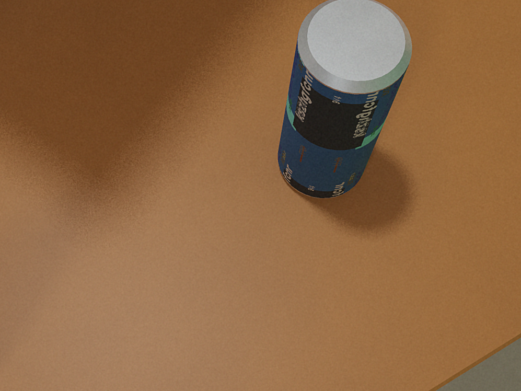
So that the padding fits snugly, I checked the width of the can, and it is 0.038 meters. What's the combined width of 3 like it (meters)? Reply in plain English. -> That would be 0.114 meters.
